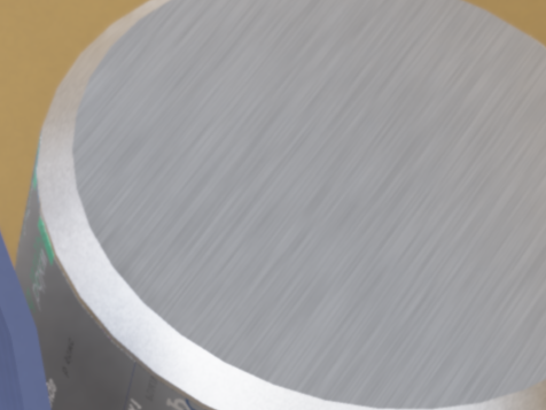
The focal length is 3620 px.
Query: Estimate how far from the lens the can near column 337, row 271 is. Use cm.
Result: 46.4 cm
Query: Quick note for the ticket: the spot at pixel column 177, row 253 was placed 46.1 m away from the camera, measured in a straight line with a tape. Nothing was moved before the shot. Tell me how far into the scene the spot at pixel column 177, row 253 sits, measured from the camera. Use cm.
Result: About 46.1 cm, going by the photo. Is 46.1 m a typo?
